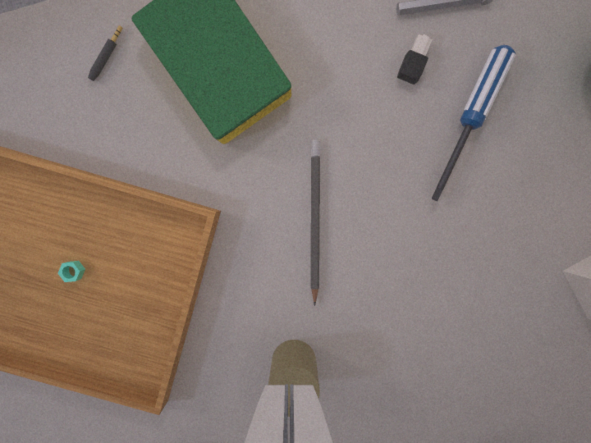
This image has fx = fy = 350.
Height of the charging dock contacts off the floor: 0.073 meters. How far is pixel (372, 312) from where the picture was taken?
Approximately 0.31 meters.
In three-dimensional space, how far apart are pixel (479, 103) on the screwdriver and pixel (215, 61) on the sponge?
Looks like 0.208 meters.
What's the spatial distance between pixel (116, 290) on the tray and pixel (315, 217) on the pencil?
~0.184 meters
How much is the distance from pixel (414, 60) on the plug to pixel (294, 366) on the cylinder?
Close to 0.256 meters.
